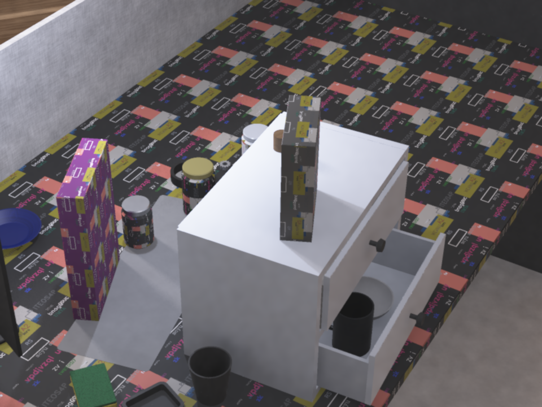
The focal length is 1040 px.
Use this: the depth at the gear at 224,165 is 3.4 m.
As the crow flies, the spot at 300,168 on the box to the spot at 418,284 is 0.6 m.
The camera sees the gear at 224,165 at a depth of 3.4 m.
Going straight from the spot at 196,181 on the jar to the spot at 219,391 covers 0.8 m.
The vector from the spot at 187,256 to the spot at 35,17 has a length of 2.7 m.
